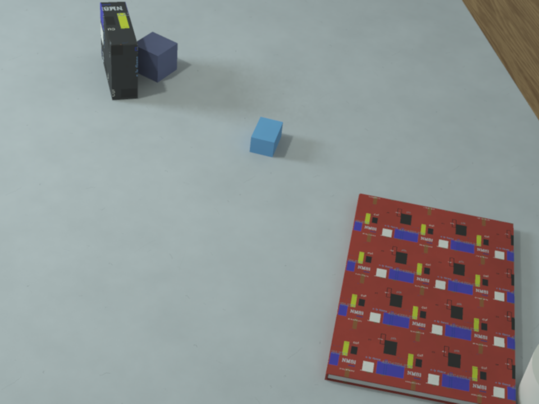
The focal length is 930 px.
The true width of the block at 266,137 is 3 centimeters.
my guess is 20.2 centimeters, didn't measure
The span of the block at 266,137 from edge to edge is 3 centimeters.
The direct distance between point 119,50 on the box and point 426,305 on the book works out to 44.3 centimeters.
